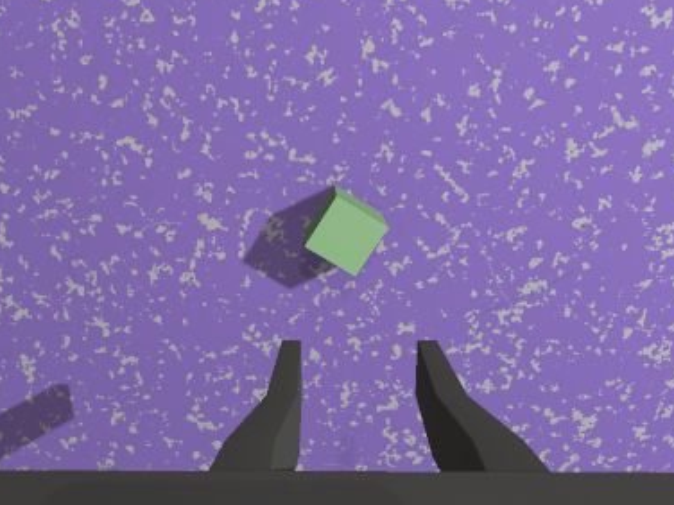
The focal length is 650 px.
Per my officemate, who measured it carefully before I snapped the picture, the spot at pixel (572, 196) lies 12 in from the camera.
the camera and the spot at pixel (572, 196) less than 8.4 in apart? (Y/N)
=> N
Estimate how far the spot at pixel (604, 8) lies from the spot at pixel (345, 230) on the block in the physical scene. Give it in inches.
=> about 5.7 in
